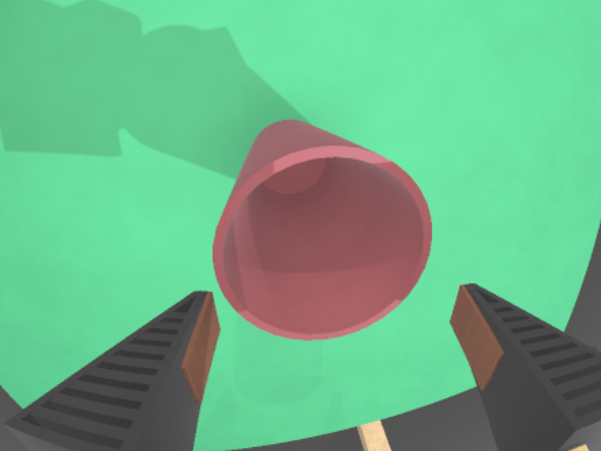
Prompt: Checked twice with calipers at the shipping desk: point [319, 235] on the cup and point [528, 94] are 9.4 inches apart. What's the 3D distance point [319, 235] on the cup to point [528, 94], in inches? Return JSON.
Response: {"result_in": 9.4}

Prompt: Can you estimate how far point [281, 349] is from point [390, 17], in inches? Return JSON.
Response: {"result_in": 12.7}

